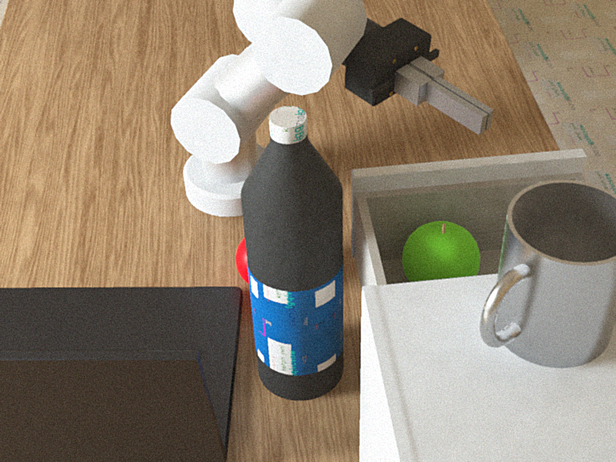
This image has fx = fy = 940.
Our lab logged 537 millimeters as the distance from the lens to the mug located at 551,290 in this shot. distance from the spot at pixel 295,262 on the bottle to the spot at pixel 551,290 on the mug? About 231 millimeters
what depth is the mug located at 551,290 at 537 millimeters
